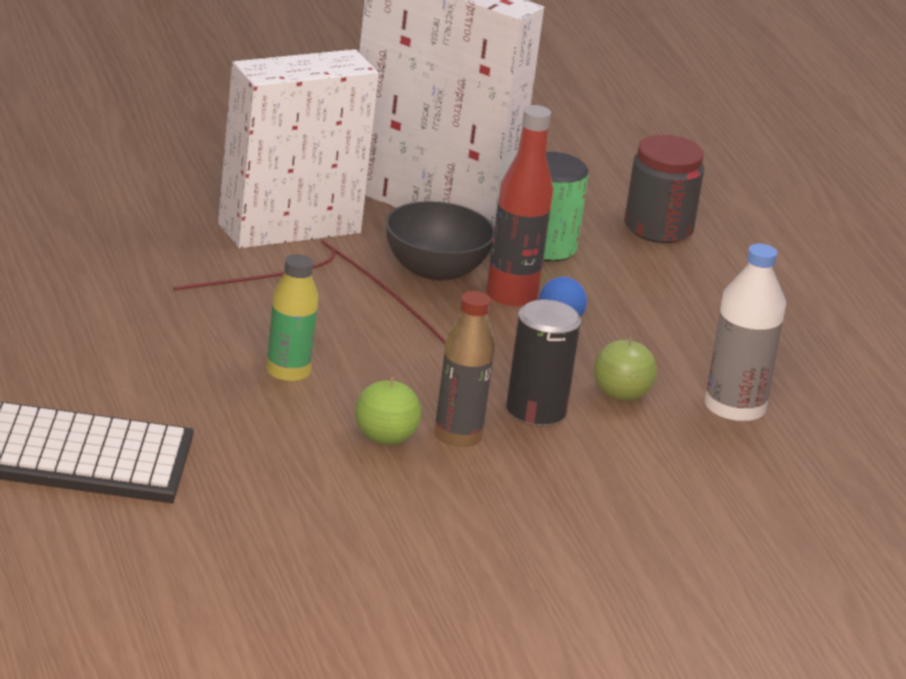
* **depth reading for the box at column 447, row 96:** 3.81 m
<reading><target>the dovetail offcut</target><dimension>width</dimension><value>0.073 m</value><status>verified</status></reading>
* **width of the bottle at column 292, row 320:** 0.05 m
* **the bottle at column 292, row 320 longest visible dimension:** 0.14 m
